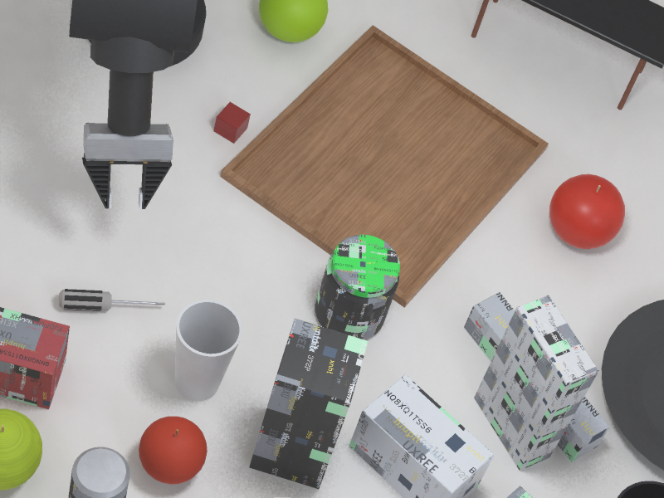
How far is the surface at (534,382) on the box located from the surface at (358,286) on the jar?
0.7 feet

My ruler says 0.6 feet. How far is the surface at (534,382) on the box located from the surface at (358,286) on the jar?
0.6 feet

